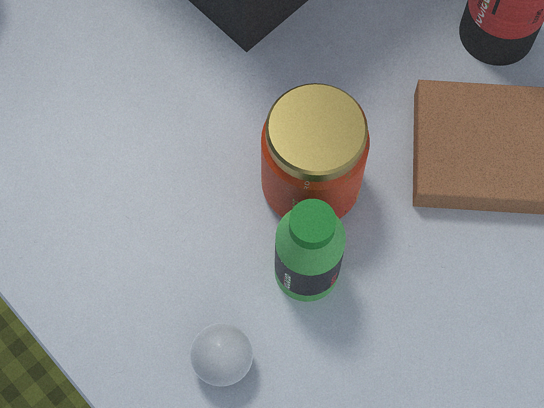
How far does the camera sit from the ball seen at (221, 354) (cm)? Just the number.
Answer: 68
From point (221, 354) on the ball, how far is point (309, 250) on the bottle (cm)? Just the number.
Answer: 9.2
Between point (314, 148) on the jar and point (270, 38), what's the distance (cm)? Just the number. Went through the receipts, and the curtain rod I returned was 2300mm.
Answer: 17.2
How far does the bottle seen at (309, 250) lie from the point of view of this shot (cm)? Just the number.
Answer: 66.1
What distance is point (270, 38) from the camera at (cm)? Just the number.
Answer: 81.9
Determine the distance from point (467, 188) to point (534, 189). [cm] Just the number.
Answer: 4.8
